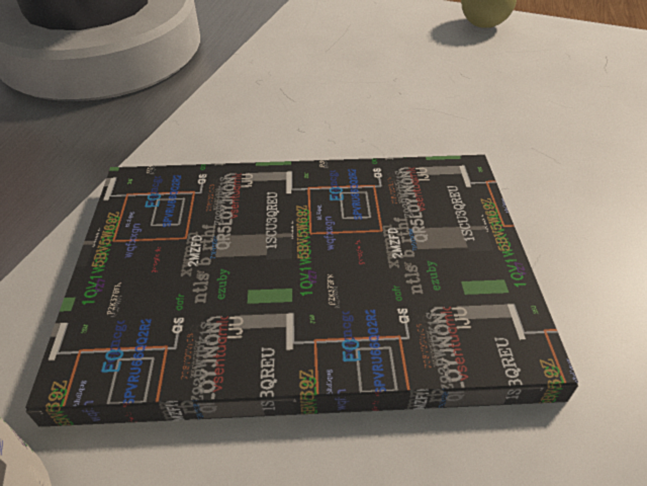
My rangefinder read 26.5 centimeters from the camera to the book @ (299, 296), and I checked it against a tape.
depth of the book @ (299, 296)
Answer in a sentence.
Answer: Measured from the camera, the book @ (299, 296) is 26.5 centimeters away.
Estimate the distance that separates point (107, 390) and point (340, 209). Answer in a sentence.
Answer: The direct distance between point (107, 390) and point (340, 209) works out to 15.1 centimeters.
